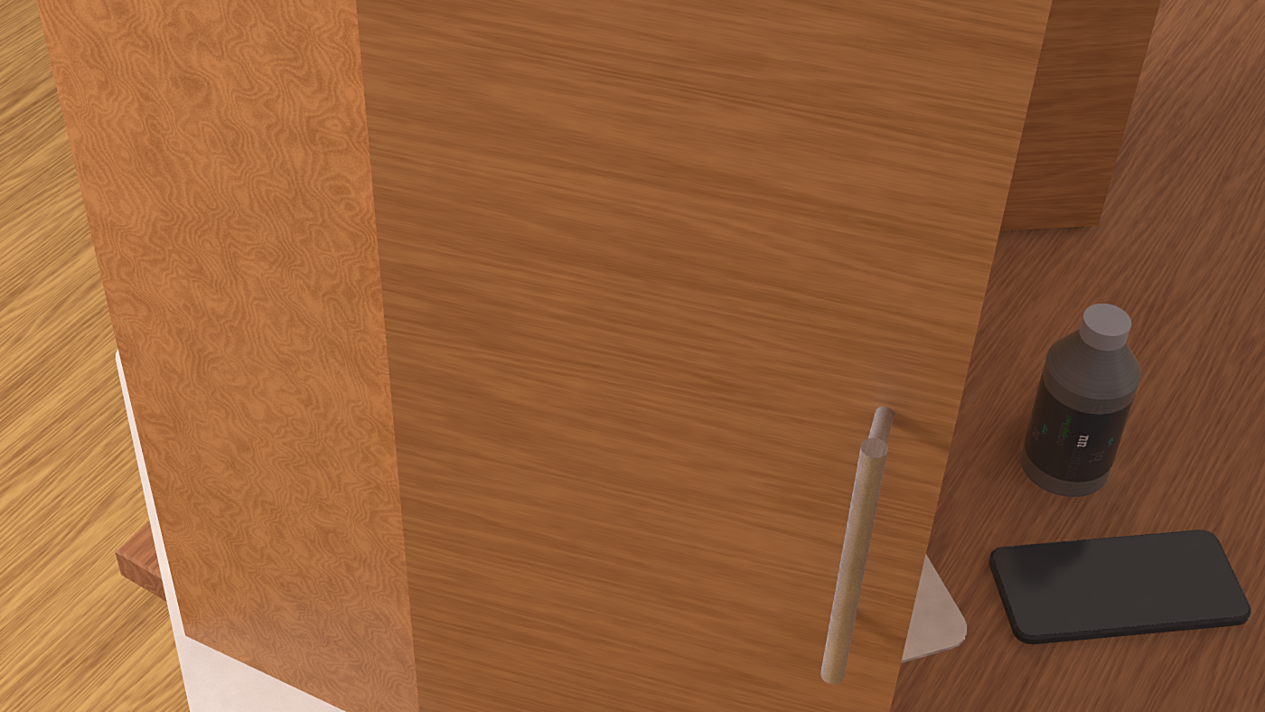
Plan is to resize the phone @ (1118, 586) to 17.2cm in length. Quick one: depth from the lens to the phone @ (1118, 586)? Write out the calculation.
Real size ≈ 15.5 cm
Opposite edges: (1001, 597), (1235, 575)
Size in the image = √((1235 − 1001)² + (597 − 575)²) = 235 px
Focal length ≈ 1800 px
Depth = focal length × real size ÷ size in the image = 1800 × 15.5 ÷ 235 = 118.7 cm
